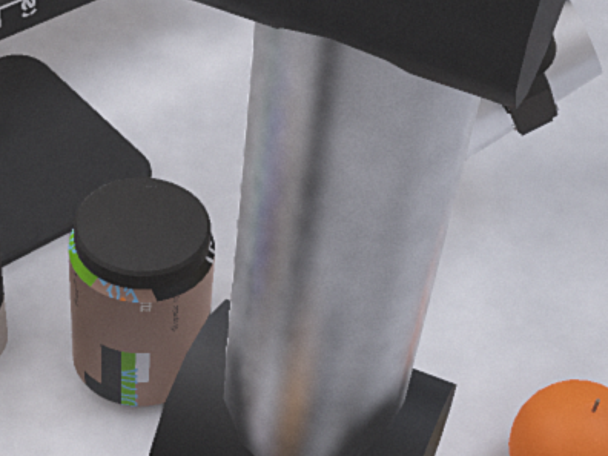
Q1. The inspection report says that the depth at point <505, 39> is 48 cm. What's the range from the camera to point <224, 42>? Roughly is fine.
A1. The depth is 145 cm.

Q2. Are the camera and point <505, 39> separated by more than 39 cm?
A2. yes

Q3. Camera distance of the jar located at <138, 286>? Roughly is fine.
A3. That's 101 cm.

